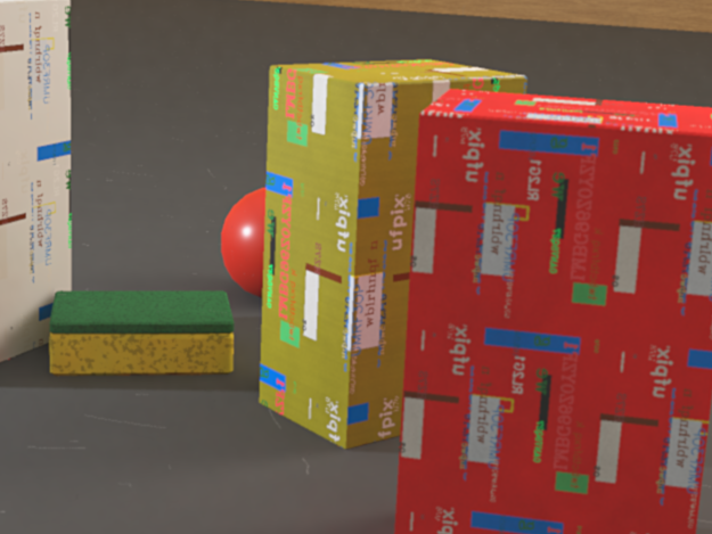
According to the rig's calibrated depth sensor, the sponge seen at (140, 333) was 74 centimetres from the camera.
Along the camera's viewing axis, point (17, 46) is 72.9 centimetres out.
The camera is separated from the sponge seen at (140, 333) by 74 centimetres.
